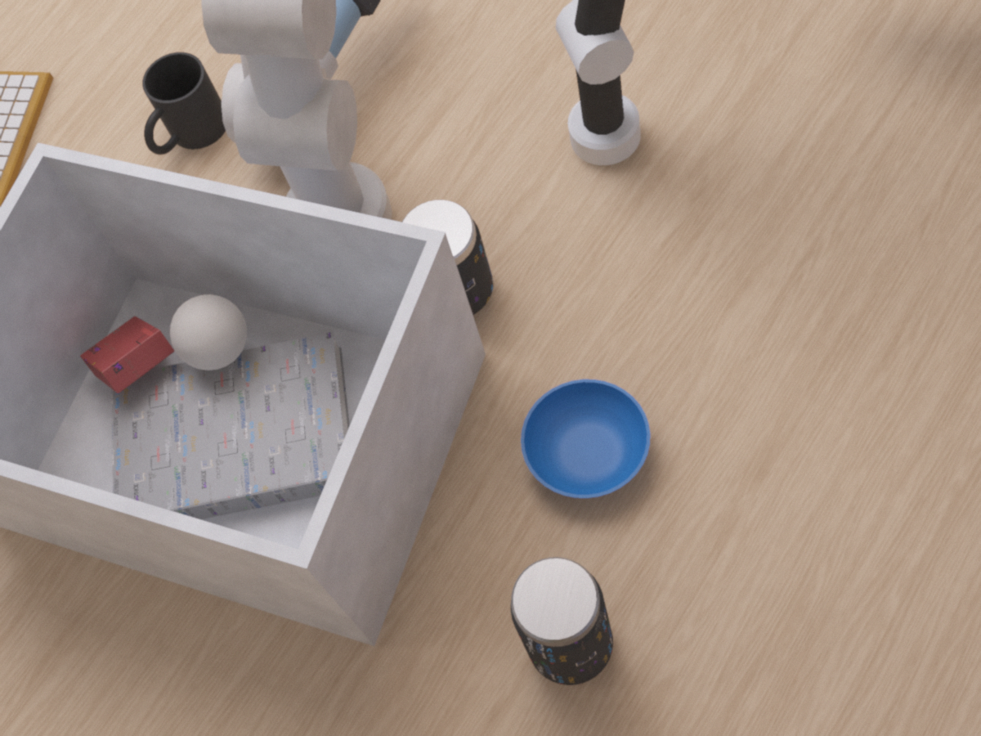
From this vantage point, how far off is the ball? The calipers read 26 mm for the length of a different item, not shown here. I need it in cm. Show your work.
Physical size: about 7.0 cm
Endpoints: (170, 332), (246, 332)
Apparent size = 246 - 170 = 76 px
Focal length: about 1290 px
Distance = focal length * physical size / apparent size = 1290 * 7.0 / 76 = 118.8 cm
